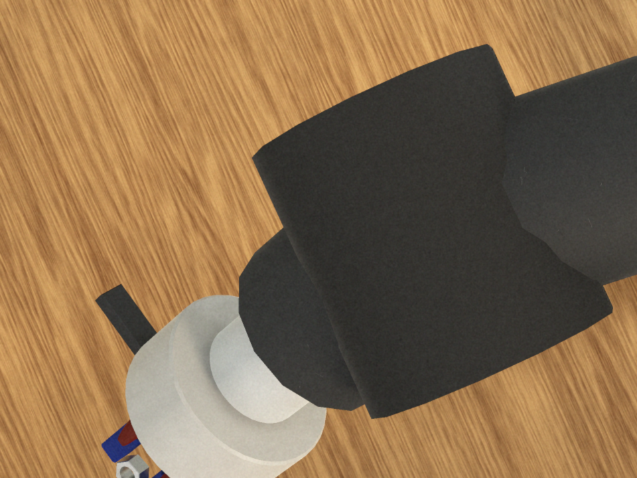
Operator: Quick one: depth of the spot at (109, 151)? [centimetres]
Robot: The distance between the lens and the spot at (109, 151) is 105.3 centimetres.
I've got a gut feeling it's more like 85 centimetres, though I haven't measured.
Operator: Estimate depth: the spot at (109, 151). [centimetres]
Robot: The depth of the spot at (109, 151) is 105.3 centimetres.
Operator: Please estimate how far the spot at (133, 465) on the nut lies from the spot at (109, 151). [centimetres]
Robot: A string stretched from the spot at (133, 465) on the nut to the spot at (109, 151) would measure 39 centimetres.
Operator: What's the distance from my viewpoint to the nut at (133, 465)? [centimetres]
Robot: The camera is separated from the nut at (133, 465) by 69.9 centimetres.
